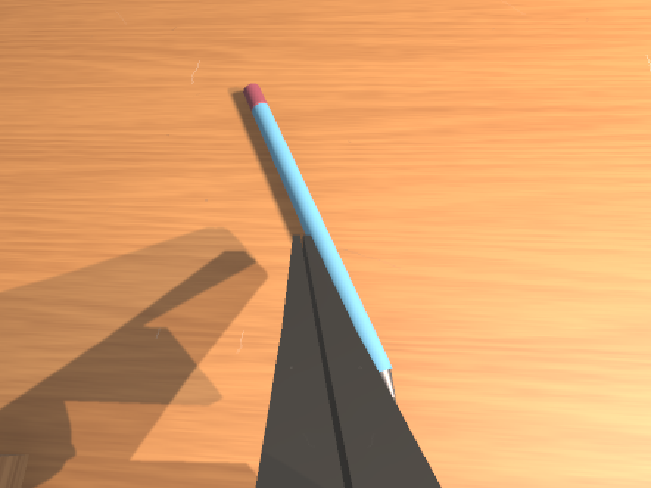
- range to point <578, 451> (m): 0.131
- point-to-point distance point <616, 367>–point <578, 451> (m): 0.03
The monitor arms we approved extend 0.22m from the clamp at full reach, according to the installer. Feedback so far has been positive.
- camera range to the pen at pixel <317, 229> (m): 0.146
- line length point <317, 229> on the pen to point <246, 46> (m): 0.117
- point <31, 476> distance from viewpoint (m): 0.114
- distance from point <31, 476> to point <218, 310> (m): 0.075
